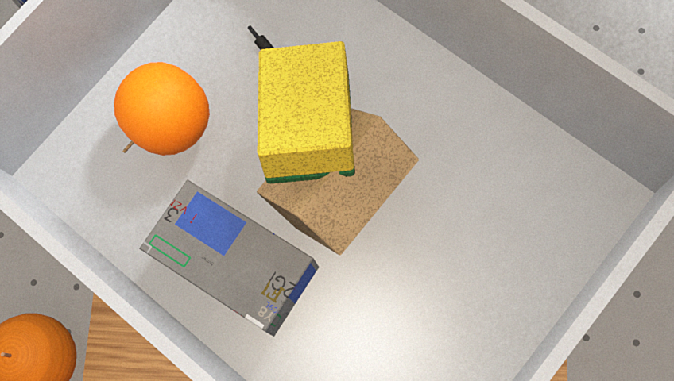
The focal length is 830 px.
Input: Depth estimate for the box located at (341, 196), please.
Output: ~537 millimeters.
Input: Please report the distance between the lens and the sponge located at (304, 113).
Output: ~525 millimeters.
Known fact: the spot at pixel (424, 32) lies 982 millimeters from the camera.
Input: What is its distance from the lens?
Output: 982 millimeters.
